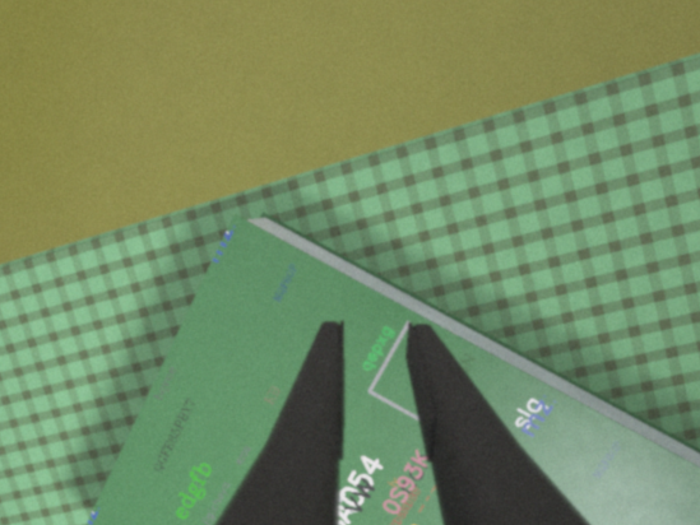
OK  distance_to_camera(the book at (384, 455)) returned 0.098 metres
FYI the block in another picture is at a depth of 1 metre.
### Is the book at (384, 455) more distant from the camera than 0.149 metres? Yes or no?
no

